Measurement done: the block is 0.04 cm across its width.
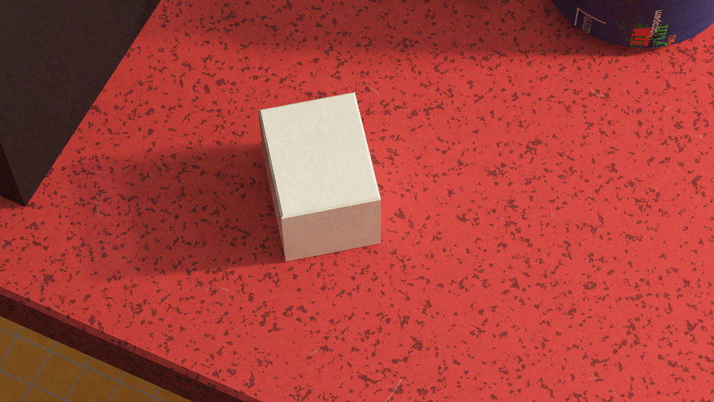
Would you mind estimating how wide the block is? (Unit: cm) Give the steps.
0.04 cm can't be right, so I'll go by the picture.
Depth ≈ 65.2 cm
Edges: (270, 186), (371, 166)
Apparent size = √((371 − 270)² + (186 − 166)²) = 103 px
Focal length ≈ 1820 px
Actual size = depth × apparent size / focal length = 65.2 × 103 / 1820 = 3.7 cm
